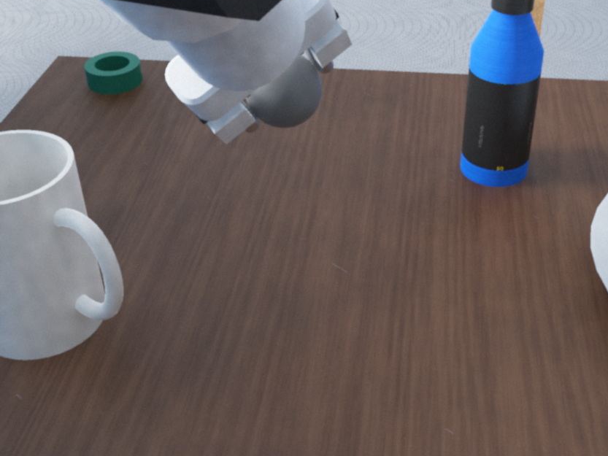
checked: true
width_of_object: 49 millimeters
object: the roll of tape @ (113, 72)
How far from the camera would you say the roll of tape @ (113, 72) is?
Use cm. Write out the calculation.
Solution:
True span = 4.9 cm (as stated)
Endpoints: (86, 78), (140, 67)
Span in pixels = √((140 - 86)² + (78 - 67)²) = 55 px
Focal length ≈ 850 px
Depth = focal length · true span / span in pixels = 850 · 4.9 / 55 = 75.7 cm
